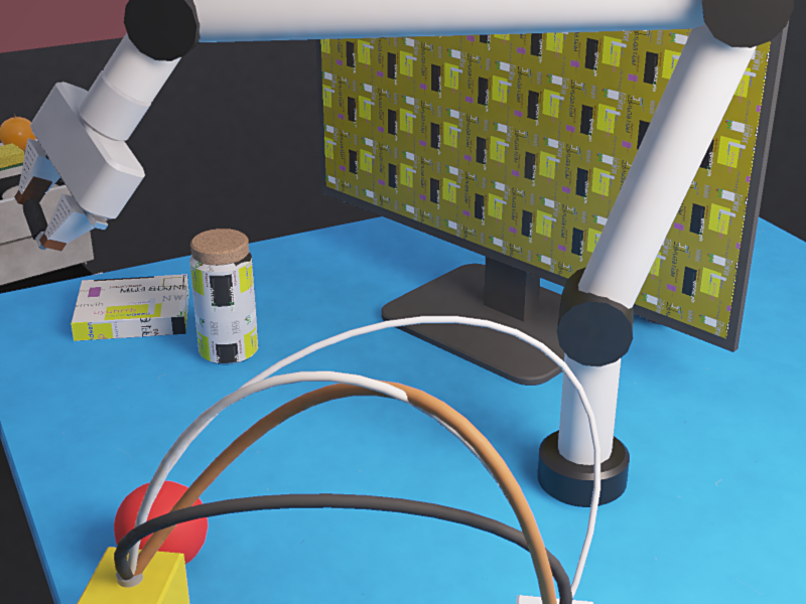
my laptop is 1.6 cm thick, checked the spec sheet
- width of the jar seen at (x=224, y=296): 6 cm
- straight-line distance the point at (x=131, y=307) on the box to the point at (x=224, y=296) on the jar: 15.6 cm
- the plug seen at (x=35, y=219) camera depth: 97.7 cm
